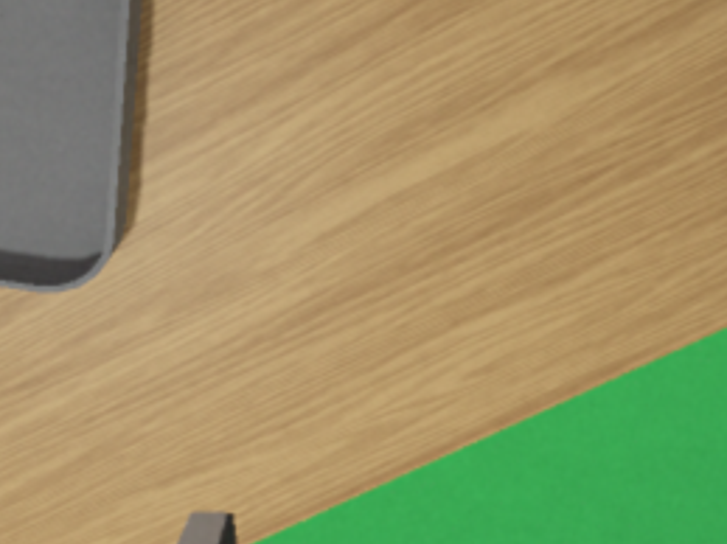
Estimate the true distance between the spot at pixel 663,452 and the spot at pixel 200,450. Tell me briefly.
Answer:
I'd say 1131 mm.
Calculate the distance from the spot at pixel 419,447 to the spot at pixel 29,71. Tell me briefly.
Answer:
233 mm or so.
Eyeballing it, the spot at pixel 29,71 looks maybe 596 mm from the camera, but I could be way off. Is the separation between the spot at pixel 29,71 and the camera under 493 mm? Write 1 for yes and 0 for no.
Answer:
1
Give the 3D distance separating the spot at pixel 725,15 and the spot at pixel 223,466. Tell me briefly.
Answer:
Around 299 mm.
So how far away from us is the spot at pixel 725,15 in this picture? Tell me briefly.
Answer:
It's roughly 324 mm from the lens.
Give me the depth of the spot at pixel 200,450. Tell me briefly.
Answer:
Roughly 438 mm.
